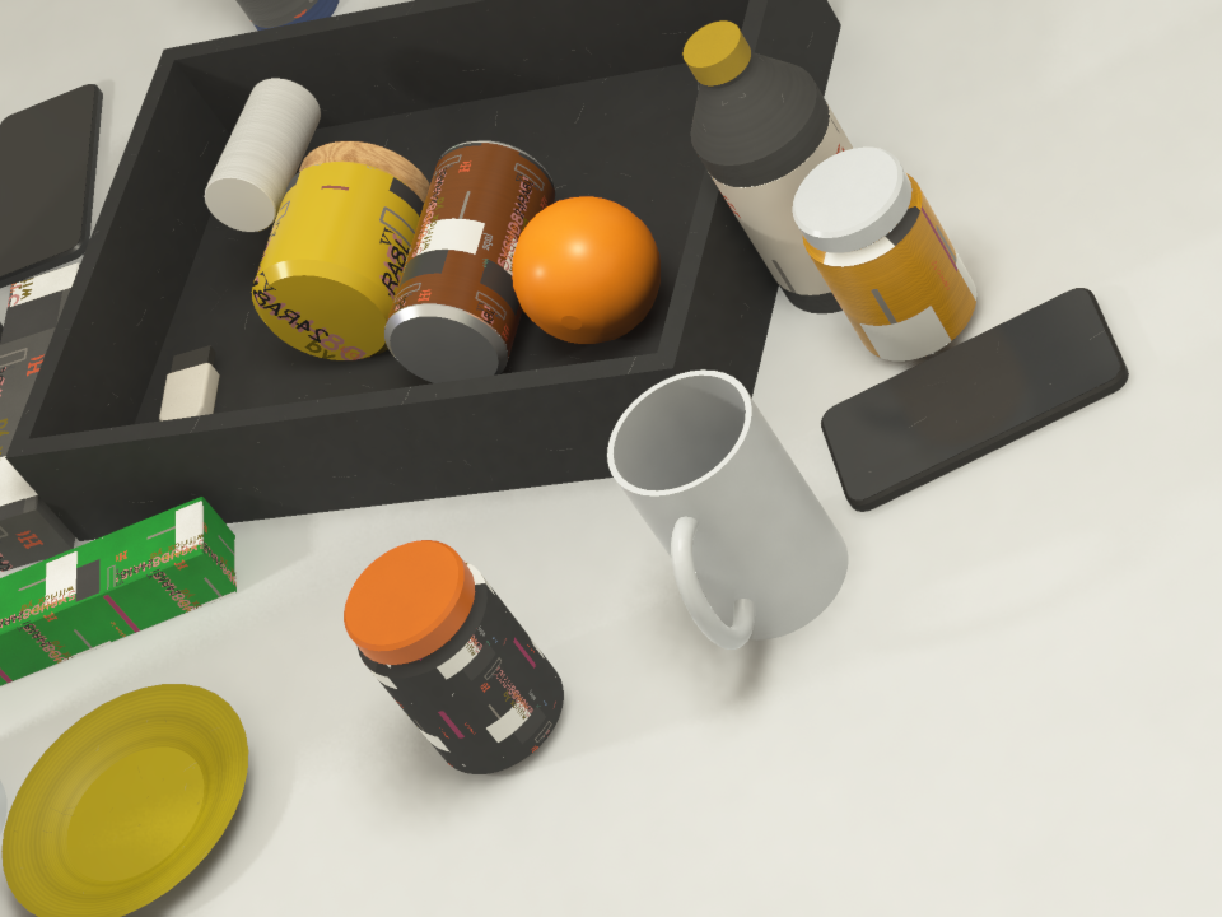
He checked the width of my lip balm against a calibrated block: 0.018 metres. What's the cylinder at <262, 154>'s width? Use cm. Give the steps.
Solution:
Distance: about 196.7 cm
Edge pixels: (229, 139), (295, 170)
Size in the image = sqrt((295 - 229)^2 + (170 - 139)^2) = 73 px
Focal length: about 3620 px
True size = distance * size in the image / focal length = 196.7 * 73 / 3620 = 4.0 cm
